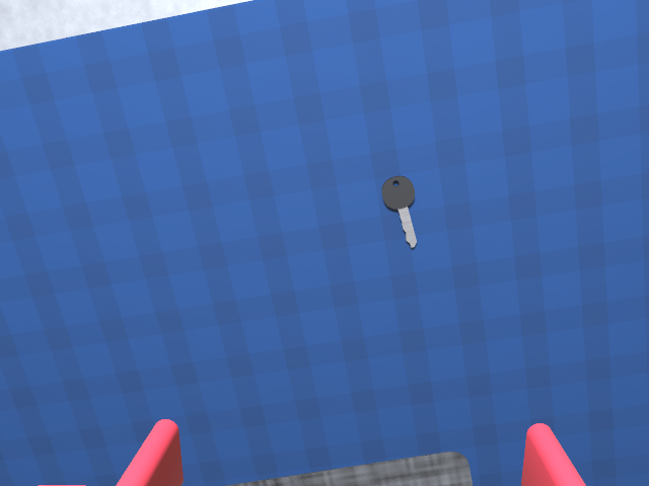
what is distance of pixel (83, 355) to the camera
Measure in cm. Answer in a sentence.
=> Measured from the camera, pixel (83, 355) is 35 cm away.
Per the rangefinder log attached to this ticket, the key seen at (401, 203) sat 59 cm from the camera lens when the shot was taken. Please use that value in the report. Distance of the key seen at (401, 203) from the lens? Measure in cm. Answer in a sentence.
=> Seen from the camera, the key seen at (401, 203) lies at a depth of 59 cm.
